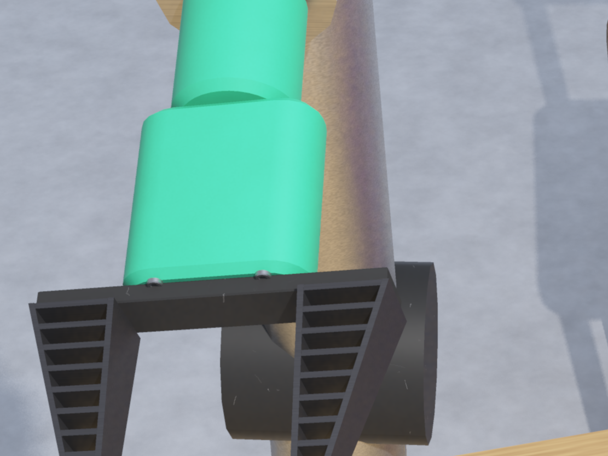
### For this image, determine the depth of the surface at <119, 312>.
0.626 m

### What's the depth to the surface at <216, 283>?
0.619 m

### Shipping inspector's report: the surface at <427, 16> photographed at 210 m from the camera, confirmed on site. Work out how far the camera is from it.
That 210 m doesn't fit this picture. I'd estimate 3.268 m.

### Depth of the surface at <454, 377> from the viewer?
2.44 m

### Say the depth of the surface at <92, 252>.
2.725 m

